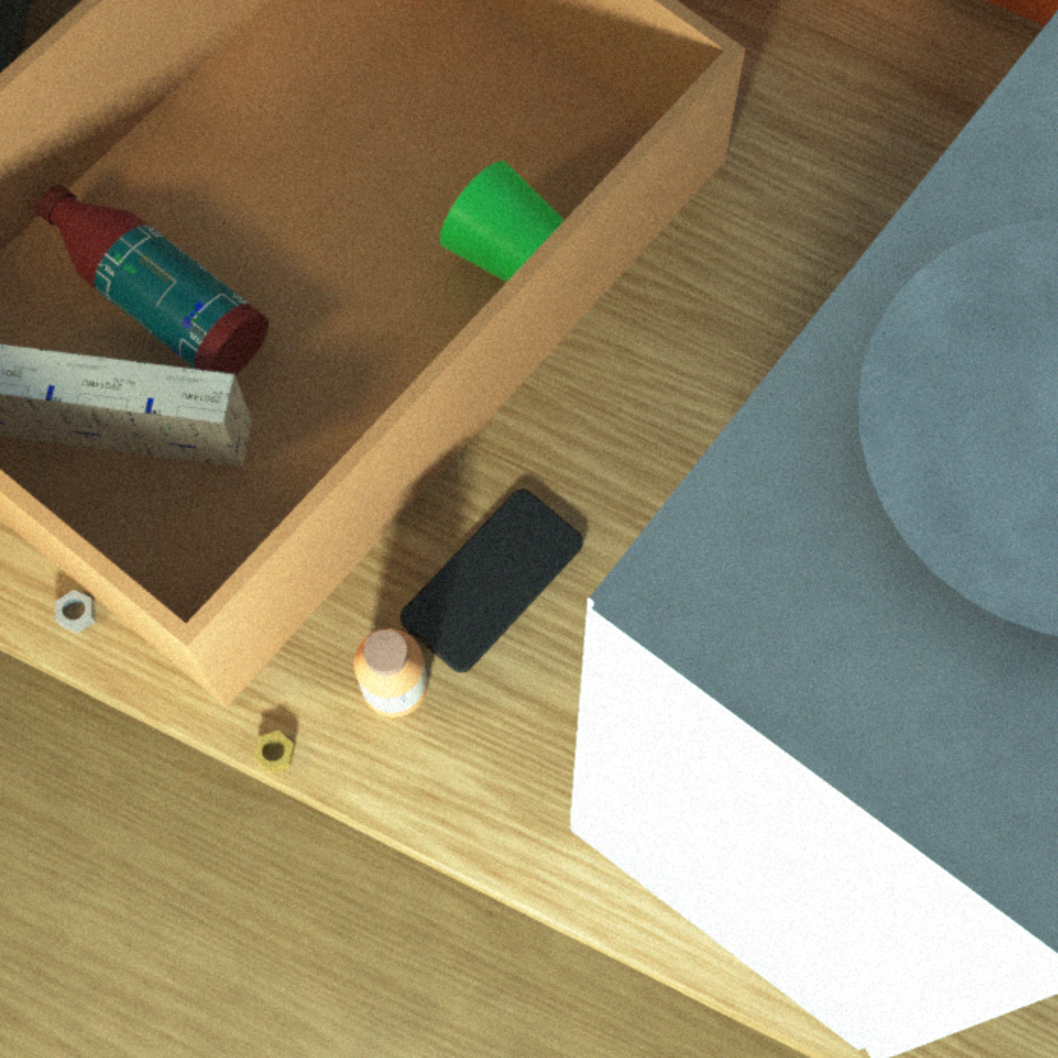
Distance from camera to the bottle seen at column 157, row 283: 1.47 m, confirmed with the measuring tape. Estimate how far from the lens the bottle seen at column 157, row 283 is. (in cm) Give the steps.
Distance from the camera ≈ 147.0 cm, as given
No estimate is needed, so the answer is 147.0 cm.
